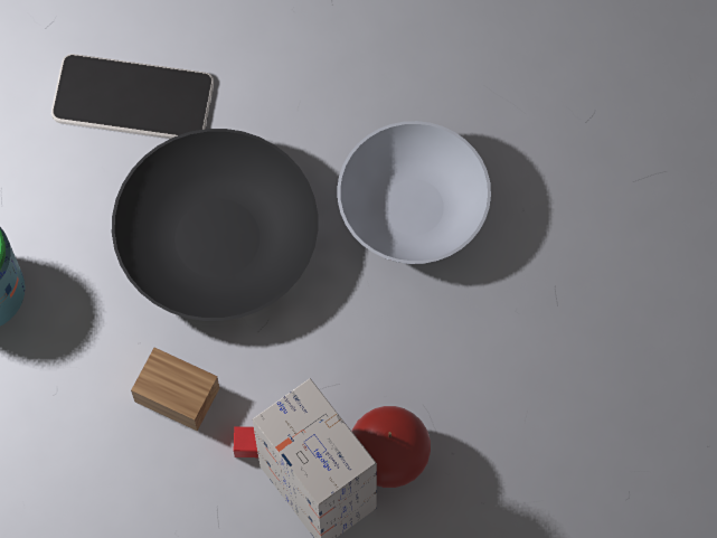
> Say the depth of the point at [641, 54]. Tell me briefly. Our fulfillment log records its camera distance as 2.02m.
That's given as 2.02m.
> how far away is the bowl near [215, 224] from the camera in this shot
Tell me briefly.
Depth: 1.96m.
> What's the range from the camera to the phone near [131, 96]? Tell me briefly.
Depth: 2m.
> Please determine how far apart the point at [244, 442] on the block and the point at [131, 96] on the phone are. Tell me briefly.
0.32m
